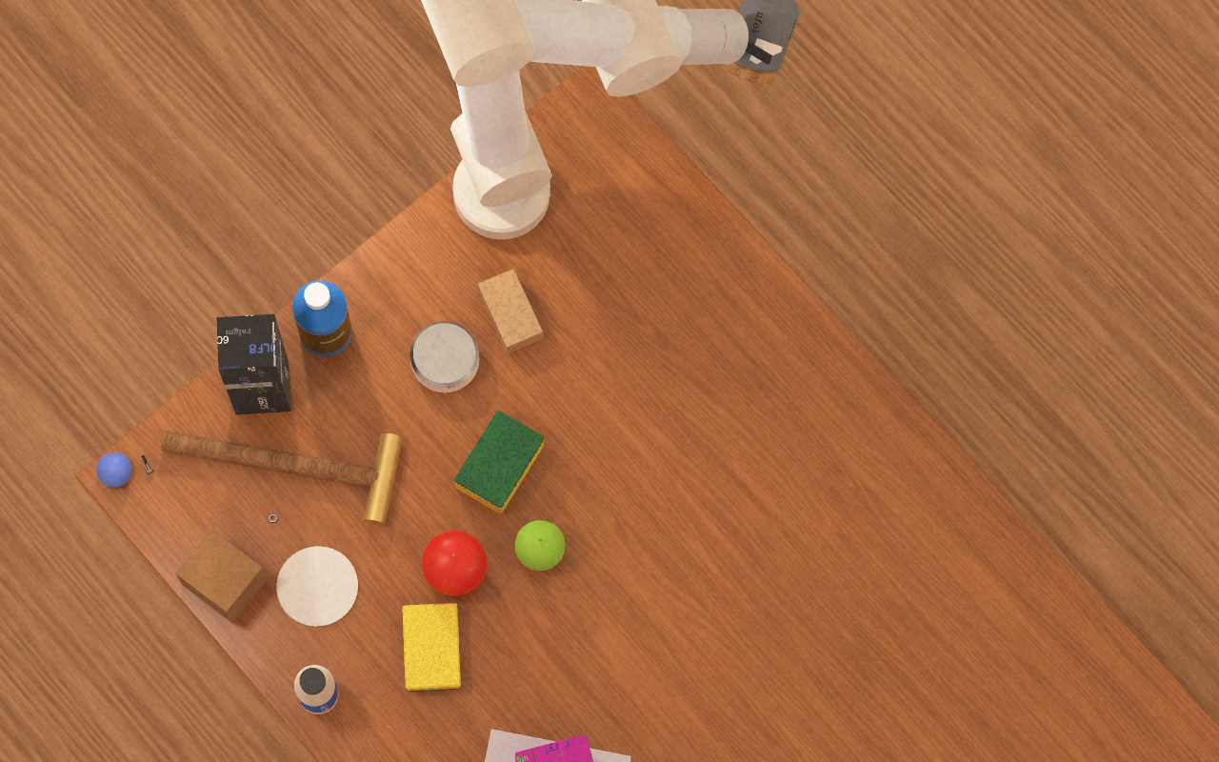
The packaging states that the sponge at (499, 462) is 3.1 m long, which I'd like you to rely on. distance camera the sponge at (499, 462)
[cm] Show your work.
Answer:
3.1 m can't be right, so I'll go by the picture.
Actual size ≈ 10.9 cm
Edge pixels: (476, 499), (522, 424)
Apparent size = √((522 − 476)² + (499 − 424)²) = 88 px
Focal length ≈ 2680 px
Depth = focal length × actual size / apparent size = 2680 × 10.9 / 88 = 332.0 cm
